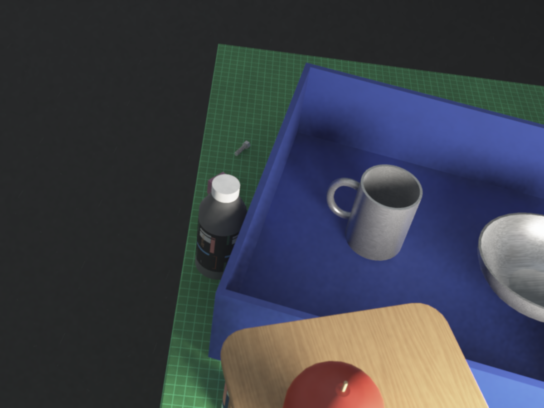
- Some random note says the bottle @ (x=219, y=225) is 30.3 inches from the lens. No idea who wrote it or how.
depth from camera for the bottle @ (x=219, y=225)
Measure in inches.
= 30.9
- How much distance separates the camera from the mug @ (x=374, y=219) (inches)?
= 33.6
